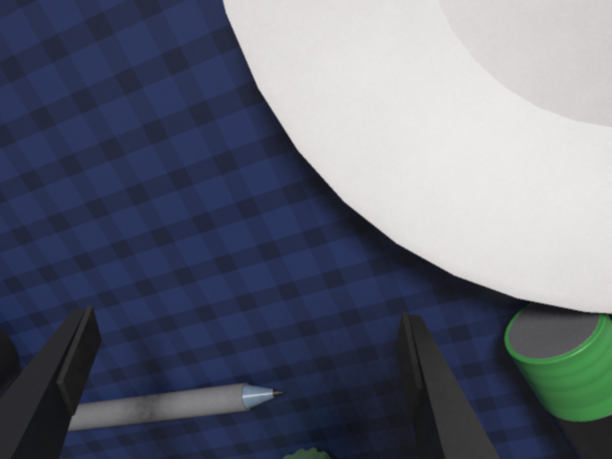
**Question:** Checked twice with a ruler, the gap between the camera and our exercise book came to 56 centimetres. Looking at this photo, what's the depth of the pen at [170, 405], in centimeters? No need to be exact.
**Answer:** 19 centimetres.

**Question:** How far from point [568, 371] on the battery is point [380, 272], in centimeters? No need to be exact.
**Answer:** 5 centimetres.

